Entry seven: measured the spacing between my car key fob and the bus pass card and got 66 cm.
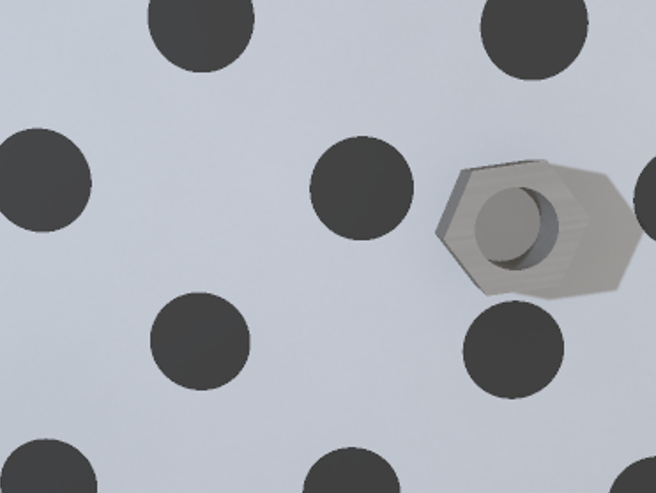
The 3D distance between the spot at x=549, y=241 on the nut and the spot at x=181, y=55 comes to 7 cm.
